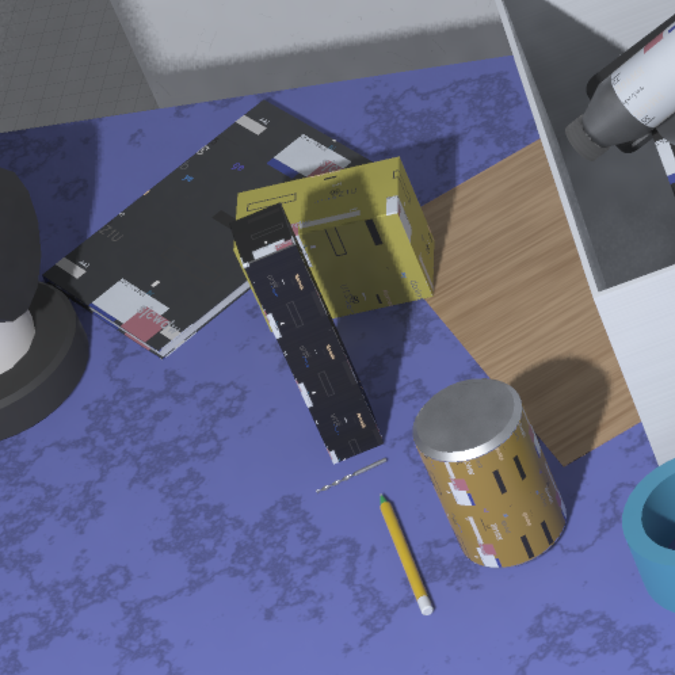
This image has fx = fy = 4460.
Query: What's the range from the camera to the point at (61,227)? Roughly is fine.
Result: 3.3 m
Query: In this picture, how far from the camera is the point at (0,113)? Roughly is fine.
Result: 4.8 m
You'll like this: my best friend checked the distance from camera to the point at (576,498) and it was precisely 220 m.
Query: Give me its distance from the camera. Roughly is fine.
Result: 220 m can't be right. It looks like about 2.9 m.
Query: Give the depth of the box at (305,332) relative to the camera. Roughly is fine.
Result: 3 m
